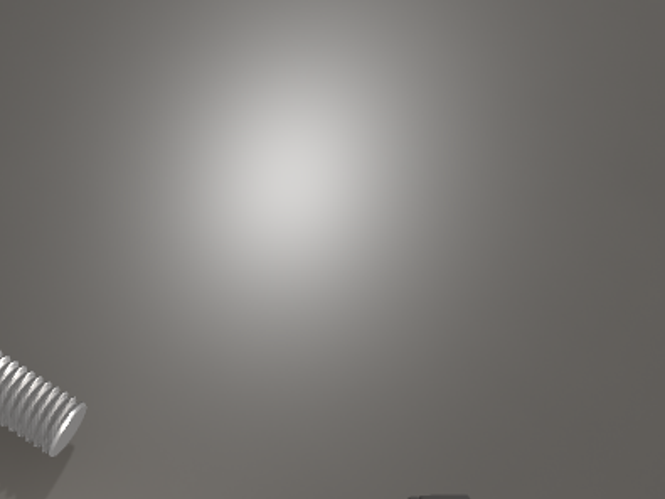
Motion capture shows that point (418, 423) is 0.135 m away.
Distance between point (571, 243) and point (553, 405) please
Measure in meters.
0.033 m

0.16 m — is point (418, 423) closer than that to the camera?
Yes

